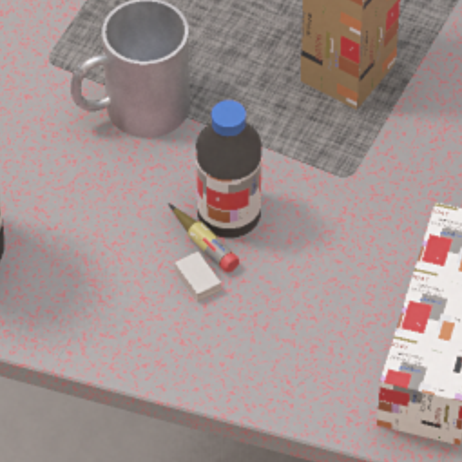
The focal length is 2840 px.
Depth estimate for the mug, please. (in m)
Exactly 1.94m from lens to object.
1.94m.
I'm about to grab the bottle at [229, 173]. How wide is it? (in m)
0.04m.
